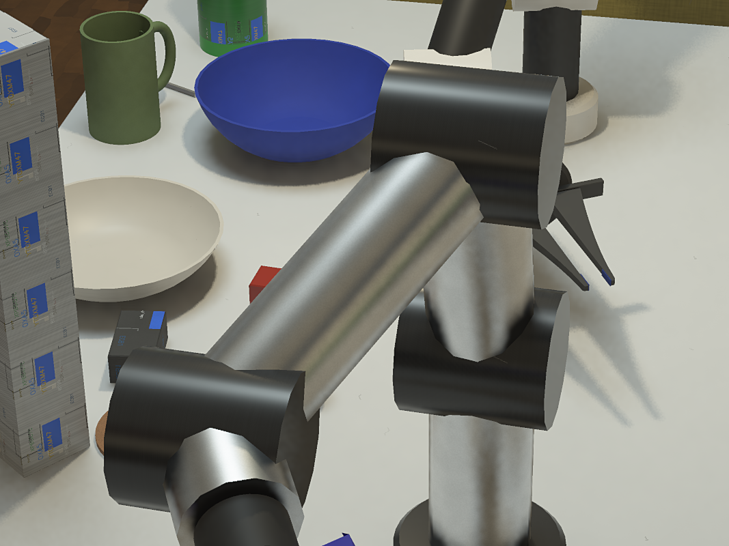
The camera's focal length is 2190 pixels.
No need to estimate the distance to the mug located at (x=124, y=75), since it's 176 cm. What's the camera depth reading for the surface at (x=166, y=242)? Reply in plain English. The depth at the surface at (x=166, y=242) is 165 cm.
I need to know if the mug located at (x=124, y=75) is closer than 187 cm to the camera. Yep
